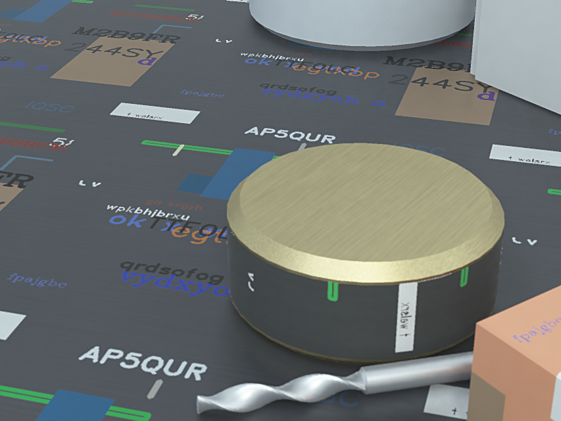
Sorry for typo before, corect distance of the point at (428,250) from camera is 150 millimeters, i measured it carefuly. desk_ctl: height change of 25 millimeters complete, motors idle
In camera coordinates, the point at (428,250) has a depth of 150 millimeters.
